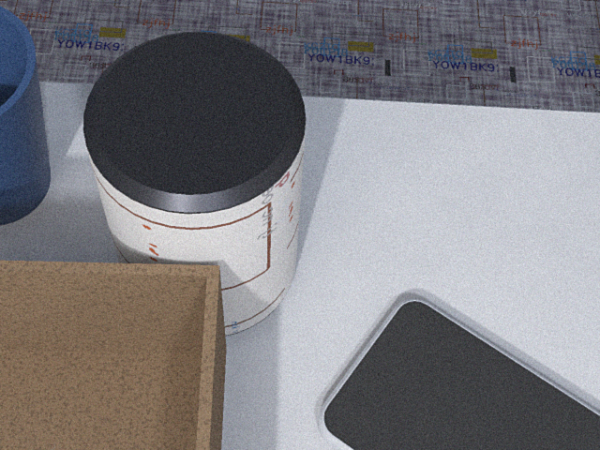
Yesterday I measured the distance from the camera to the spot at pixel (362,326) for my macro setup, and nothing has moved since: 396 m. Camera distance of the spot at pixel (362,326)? It looks closer to 396 millimeters, so I'd double-check that 396 m.
